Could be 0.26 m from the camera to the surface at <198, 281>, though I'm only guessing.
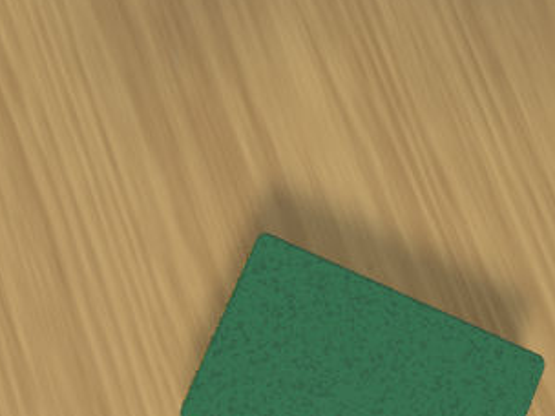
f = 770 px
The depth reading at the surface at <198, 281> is 0.287 m.
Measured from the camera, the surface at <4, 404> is 0.273 m away.
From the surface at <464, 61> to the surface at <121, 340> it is 0.173 m.
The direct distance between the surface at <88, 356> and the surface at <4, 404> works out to 0.035 m.
